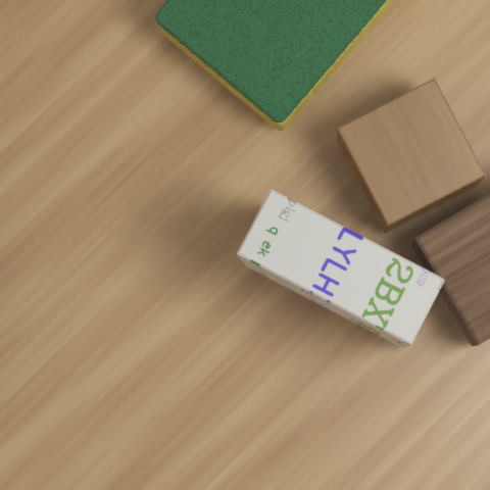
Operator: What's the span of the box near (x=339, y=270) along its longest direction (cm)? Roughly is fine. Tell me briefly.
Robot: About 7 cm.
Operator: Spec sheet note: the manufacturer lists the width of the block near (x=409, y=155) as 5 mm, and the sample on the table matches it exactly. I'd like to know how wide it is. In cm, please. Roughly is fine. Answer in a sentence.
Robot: About 5 cm, going by the photo. Is 5 mm a typo?
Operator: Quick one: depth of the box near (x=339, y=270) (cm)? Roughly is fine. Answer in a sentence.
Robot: It's roughly 72 cm from the lens.
